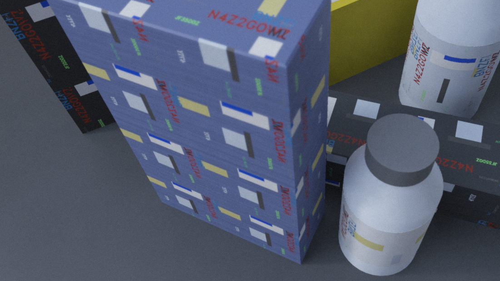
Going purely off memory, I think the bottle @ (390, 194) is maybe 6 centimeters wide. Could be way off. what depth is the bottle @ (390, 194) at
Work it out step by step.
Actual span ≈ 4.4 cm
Endpoints: (344, 173), (433, 214)
Span in the image = √((433 - 344)² + (214 - 173)²) = 98 px
Focal length ≈ 490 px
Depth = focal length · actual span / span in the image = 490 · 4.4 / 98 = 22.0 cm
